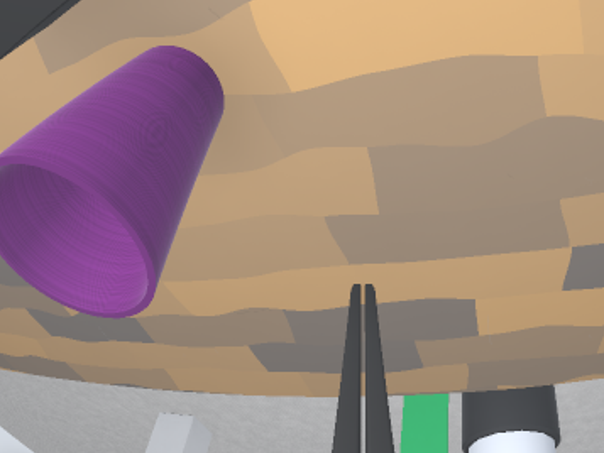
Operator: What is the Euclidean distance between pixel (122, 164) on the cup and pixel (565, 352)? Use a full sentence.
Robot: The direct distance between pixel (122, 164) on the cup and pixel (565, 352) works out to 31.4 cm.
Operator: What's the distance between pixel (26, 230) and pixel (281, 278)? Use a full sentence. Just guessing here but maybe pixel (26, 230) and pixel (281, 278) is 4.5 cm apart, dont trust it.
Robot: The direct distance between pixel (26, 230) and pixel (281, 278) works out to 16.7 cm.
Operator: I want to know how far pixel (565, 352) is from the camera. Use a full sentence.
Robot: The z-distance from the camera to pixel (565, 352) is 31.9 cm.
